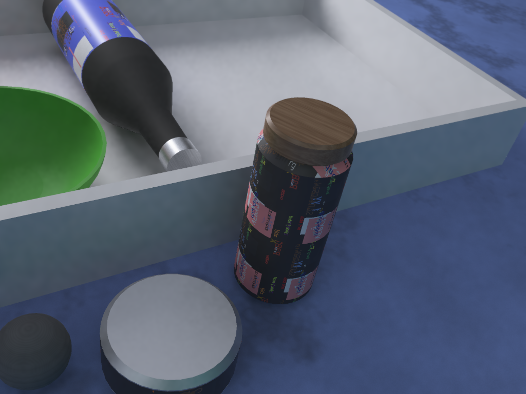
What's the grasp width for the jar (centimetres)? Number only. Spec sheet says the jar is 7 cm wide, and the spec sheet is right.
7
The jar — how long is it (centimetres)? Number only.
17.7
